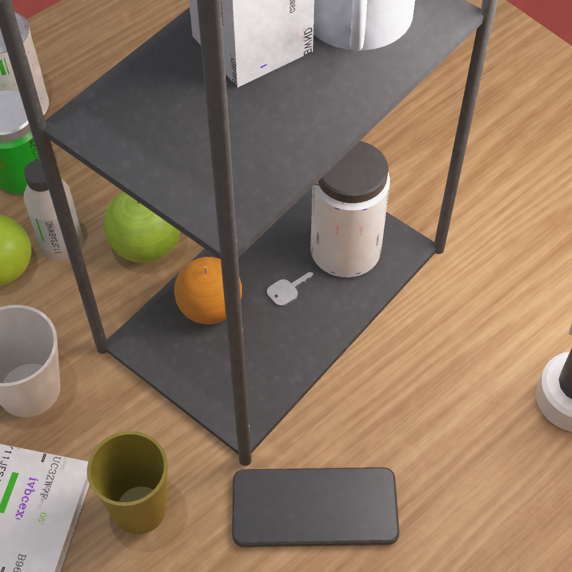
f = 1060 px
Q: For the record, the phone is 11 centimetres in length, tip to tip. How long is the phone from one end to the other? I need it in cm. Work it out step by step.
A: True size ~ 11.0 cm (from the question)
So the length is 11.0 cm.
